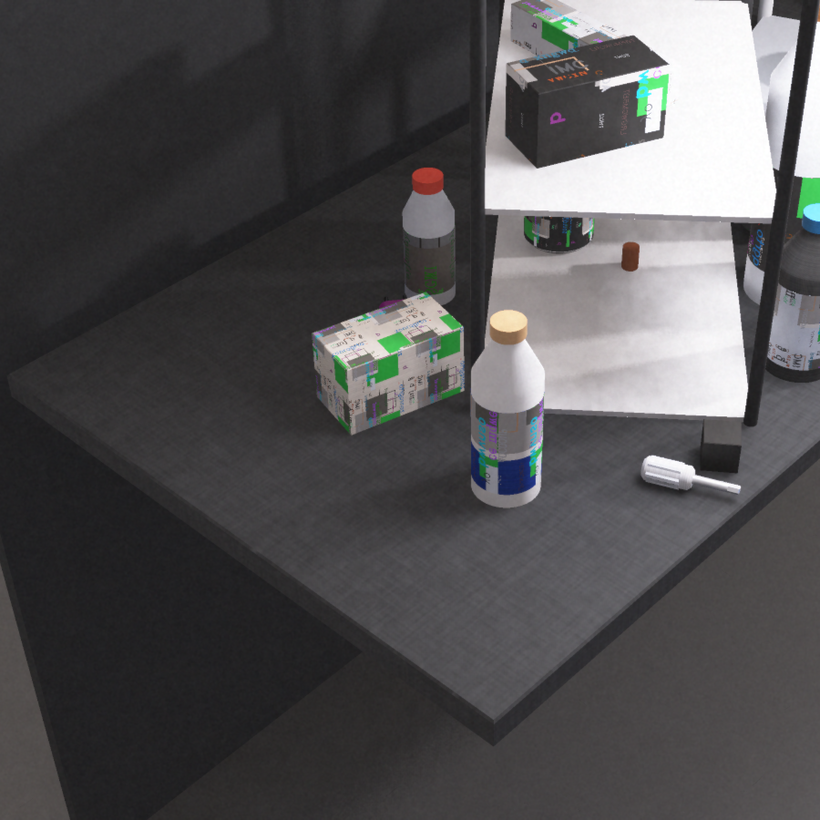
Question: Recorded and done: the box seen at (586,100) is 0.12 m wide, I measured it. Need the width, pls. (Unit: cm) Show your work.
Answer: Physical size = 12.0 cm (given)
Answer: 12.0 cm
